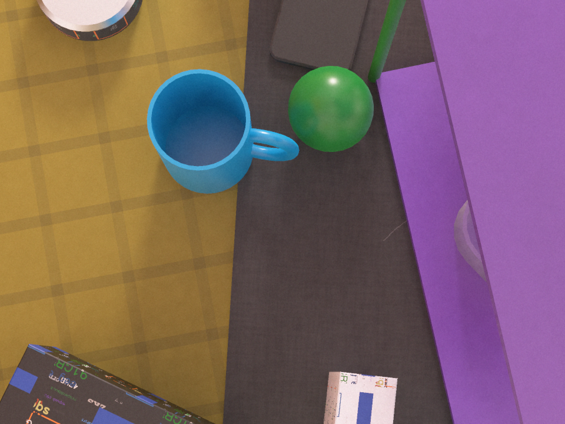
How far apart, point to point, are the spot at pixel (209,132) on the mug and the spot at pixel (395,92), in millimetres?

153 millimetres

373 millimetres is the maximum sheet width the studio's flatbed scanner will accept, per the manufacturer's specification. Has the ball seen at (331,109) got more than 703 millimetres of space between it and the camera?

yes

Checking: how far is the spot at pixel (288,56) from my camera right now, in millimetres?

932 millimetres

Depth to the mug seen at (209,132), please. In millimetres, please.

928 millimetres

